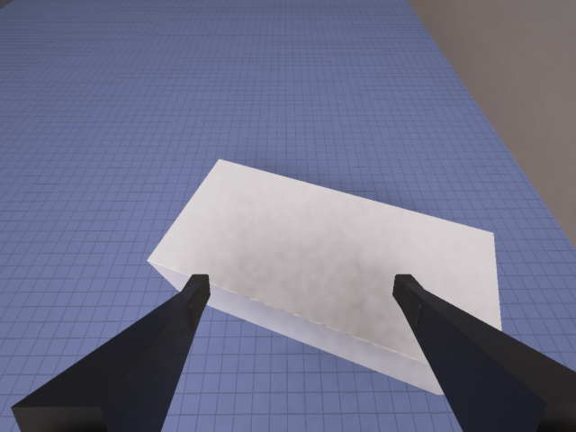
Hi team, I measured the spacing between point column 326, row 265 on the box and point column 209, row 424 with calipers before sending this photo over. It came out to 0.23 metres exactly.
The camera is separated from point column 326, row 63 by 0.76 metres.
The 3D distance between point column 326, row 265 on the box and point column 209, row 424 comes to 0.23 metres.
